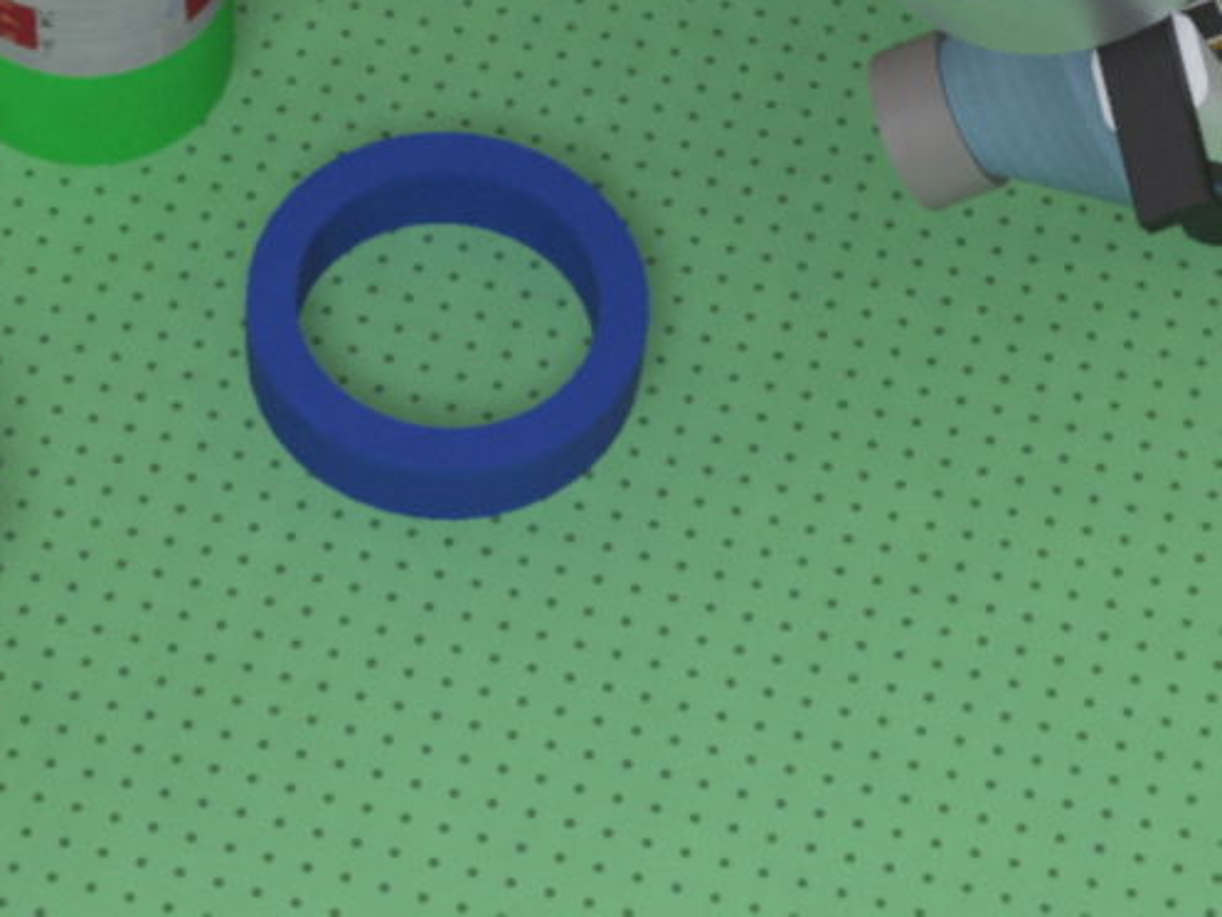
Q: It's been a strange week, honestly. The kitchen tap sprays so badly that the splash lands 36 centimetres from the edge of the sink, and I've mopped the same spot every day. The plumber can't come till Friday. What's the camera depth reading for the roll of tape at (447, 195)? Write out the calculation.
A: Real size ≈ 9.9 cm
Endpoints: (247, 325), (646, 325)
Size in pixels = 646 - 247 = 399 px
Focal length ≈ 4530 px
Distance from the camera = focal length * real size / size in pixels = 4530 * 9.9 / 399 = 112.4 cm
